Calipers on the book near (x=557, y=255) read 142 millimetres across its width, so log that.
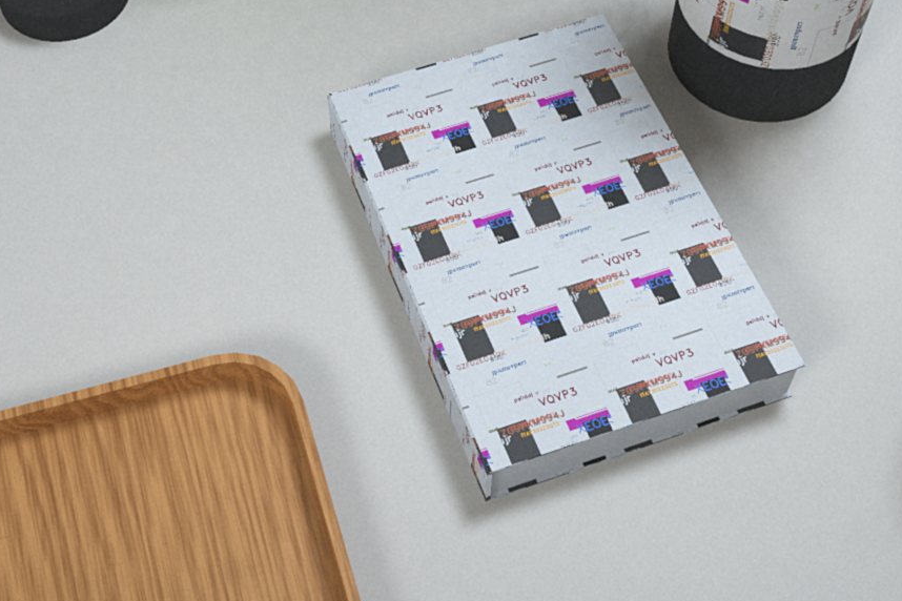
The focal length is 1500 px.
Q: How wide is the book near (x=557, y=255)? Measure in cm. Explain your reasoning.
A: Actual size = 14.2 cm (given)
Answer: 14.2 cm
